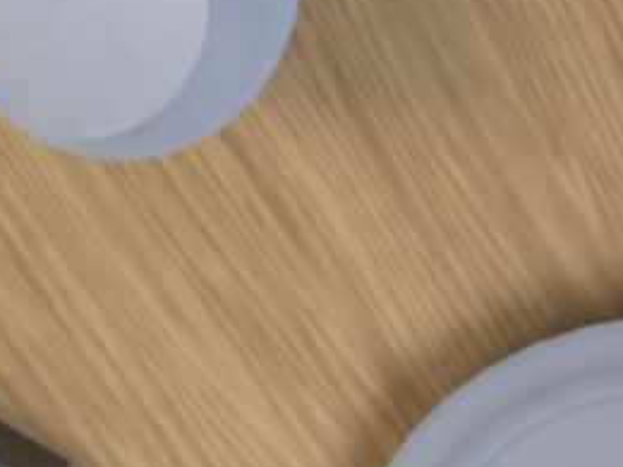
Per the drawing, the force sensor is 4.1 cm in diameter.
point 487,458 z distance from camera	26 cm
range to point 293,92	23 cm
